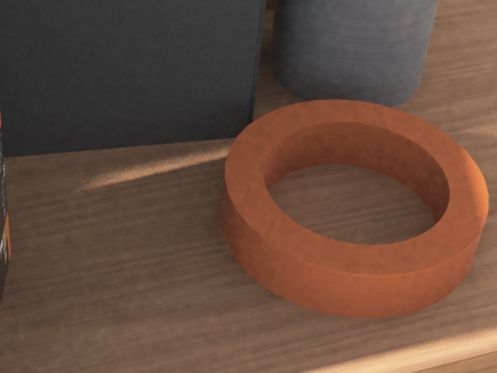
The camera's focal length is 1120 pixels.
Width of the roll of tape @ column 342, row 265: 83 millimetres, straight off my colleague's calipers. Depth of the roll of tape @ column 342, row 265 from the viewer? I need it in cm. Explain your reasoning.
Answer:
Real size = 8.3 cm, as given
Edges: (224, 170), (477, 246)
Size in pixels = √((477 - 224)² + (246 - 170)²) = 264 px
Depth = focal length × real size / size in pixels = 1120 × 8.3 / 264 = 35.2 cm
